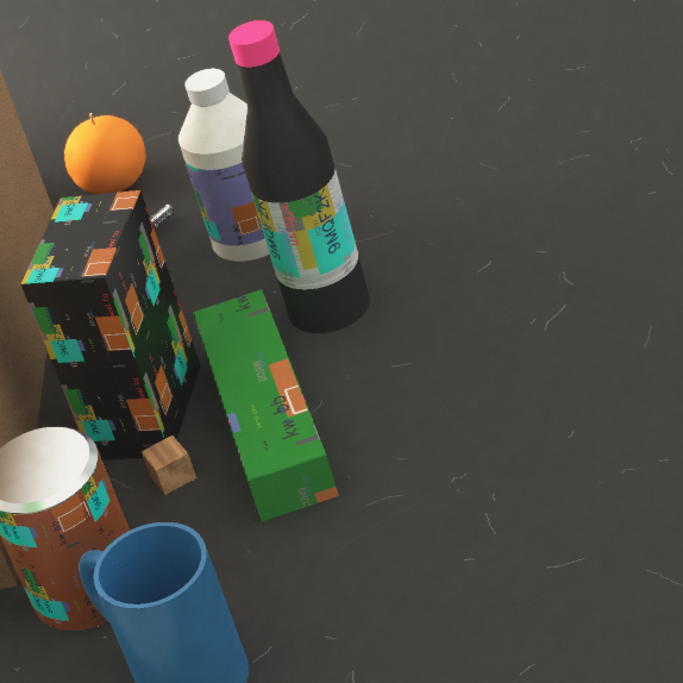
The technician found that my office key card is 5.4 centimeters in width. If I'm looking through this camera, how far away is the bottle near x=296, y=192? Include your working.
Actual size ≈ 5.8 cm
Endpoints: (250, 188), (333, 164)
Size in the image = √((333 - 250)² + (188 - 164)²) = 86 px
Focal length ≈ 1860 px
Depth = focal length · actual size / size in the image = 1860 · 5.8 / 86 = 125.4 cm
